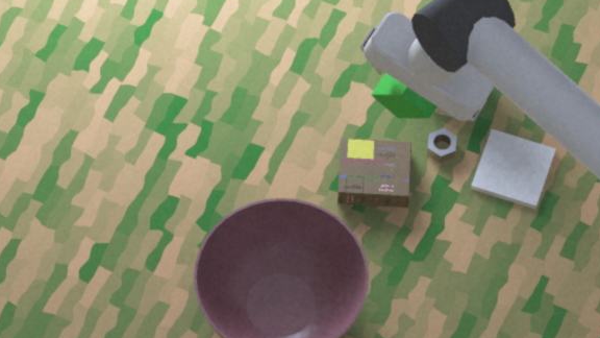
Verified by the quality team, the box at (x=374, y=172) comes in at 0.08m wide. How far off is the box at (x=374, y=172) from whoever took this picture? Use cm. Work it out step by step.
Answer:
True span ≈ 8.0 cm (as stated)
Endpoints: (340, 170), (410, 174)
Span in the image = √((410 - 340)² + (174 - 170)²) = 70 px
Focal length ≈ 2740 px
Distance = focal length · true span / span in the image = 2740 · 8.0 / 70 = 313.1 cm
